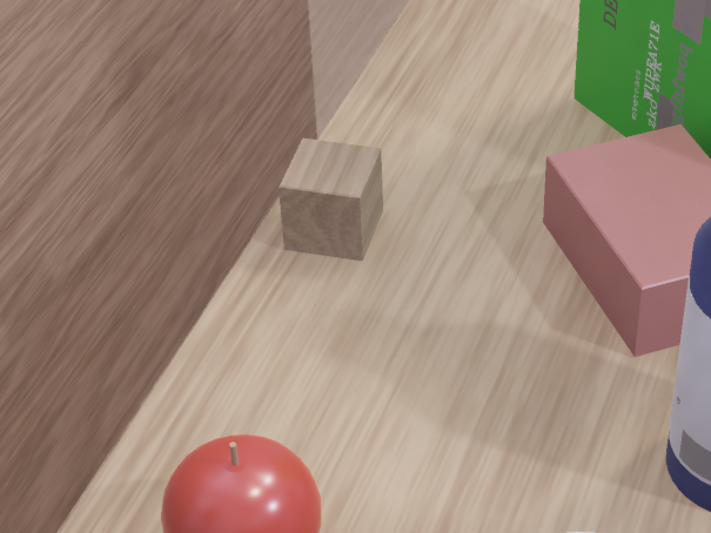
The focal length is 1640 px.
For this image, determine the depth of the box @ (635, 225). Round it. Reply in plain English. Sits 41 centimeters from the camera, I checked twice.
The camera is 41 centimeters from the box @ (635, 225).

